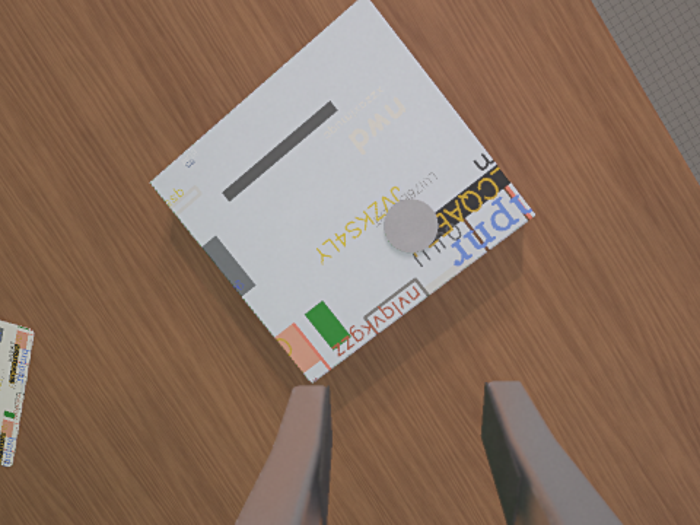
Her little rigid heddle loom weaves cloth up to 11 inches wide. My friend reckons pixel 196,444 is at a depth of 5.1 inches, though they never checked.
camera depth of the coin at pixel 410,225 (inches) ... 10.1
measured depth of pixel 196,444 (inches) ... 12.5
